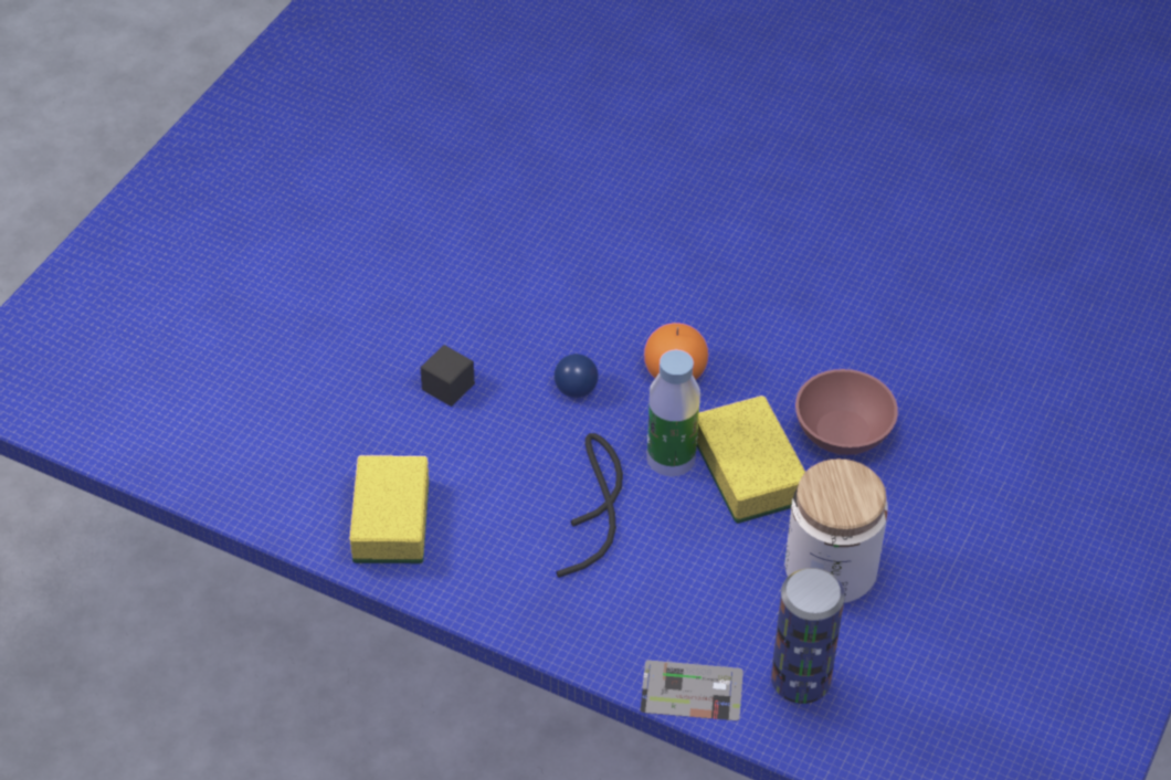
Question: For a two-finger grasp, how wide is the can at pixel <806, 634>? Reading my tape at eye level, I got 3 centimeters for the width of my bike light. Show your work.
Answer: Distance: about 187.6 cm
Endpoints: (777, 631), (838, 640)
Size in pixels = sqrt((838 - 777)^2 + (640 - 631)^2) = 62 px
Focal length: about 2240 px
True size = distance * size in pixels / focal length = 187.6 * 62 / 2240 = 5.2 cm
